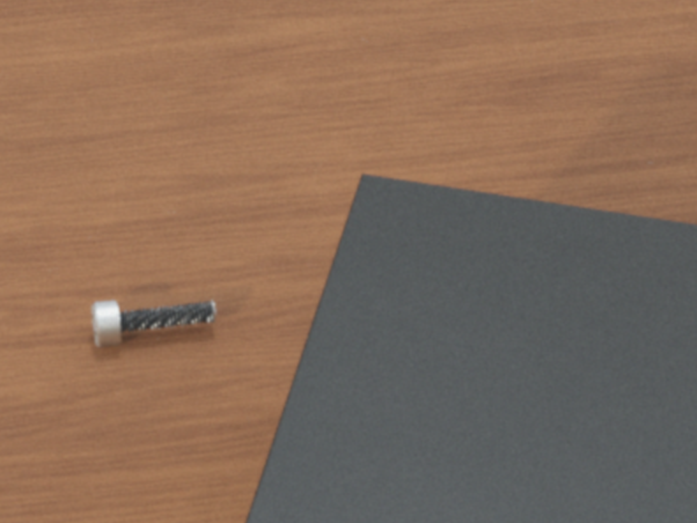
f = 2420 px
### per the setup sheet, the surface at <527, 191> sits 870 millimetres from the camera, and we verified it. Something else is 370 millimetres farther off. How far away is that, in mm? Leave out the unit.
1240

